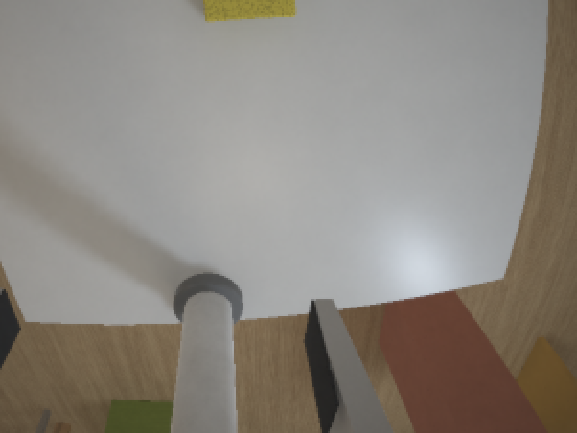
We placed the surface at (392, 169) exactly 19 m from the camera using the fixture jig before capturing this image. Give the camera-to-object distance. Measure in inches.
Roughly 18.7 inches. The 19 m figure must have the wrong number or unit.
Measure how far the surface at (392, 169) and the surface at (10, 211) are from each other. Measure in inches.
Just about 18.6 inches.
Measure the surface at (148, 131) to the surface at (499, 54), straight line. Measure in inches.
approx 16.7 inches
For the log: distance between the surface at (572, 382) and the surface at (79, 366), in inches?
Around 91.8 inches.
